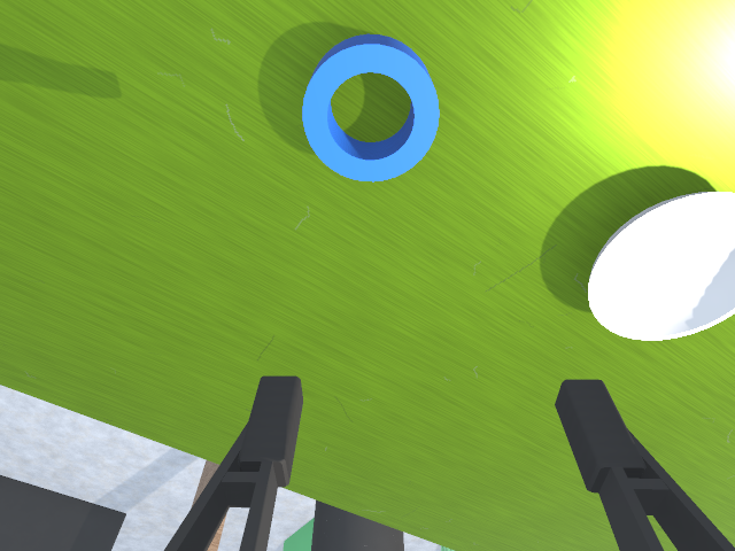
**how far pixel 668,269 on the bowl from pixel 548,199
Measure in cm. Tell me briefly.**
Close to 7.4 cm.

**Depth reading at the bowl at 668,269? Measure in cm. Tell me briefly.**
23 cm, roughly.

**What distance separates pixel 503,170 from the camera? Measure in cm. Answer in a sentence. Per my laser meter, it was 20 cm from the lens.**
The depth is 20 cm.

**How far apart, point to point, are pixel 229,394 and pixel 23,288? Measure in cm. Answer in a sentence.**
I get 12 cm.

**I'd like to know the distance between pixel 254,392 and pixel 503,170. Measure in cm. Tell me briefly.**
18.9 cm

